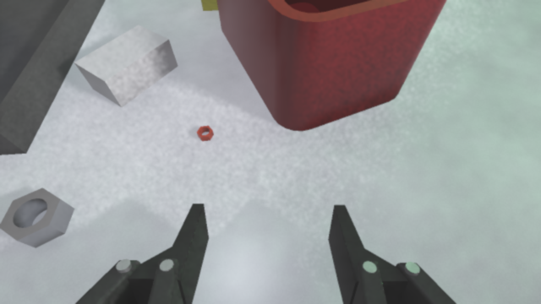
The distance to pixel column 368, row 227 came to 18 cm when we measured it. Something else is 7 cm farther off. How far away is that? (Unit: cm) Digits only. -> 25
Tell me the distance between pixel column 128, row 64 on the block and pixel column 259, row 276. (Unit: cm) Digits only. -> 20
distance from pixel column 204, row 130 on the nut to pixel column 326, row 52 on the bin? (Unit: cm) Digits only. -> 11
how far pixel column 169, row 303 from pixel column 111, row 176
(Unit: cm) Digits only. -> 14
